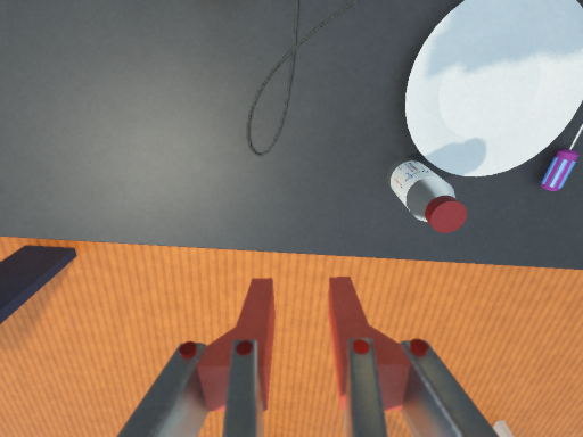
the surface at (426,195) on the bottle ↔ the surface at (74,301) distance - 180.8 centimeters
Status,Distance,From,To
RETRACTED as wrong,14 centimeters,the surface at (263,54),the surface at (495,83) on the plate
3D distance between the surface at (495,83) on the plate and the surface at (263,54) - 23.7 centimeters
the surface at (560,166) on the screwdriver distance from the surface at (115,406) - 242.4 centimeters
